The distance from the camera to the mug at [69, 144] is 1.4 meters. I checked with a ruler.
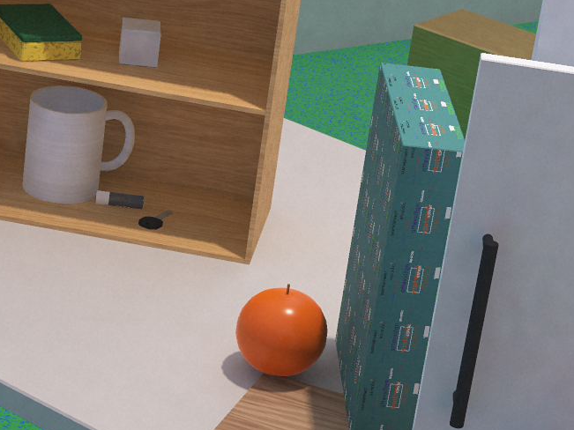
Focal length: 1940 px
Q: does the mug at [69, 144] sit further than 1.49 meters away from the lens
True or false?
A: false
